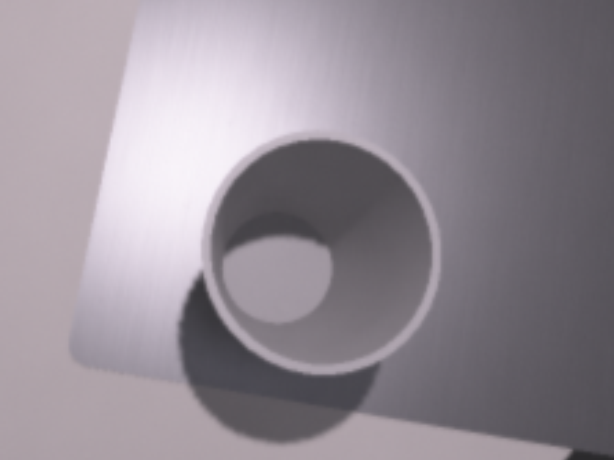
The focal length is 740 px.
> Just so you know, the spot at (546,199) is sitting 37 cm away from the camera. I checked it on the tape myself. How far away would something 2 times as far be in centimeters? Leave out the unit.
74
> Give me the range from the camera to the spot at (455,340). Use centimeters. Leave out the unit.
35.3
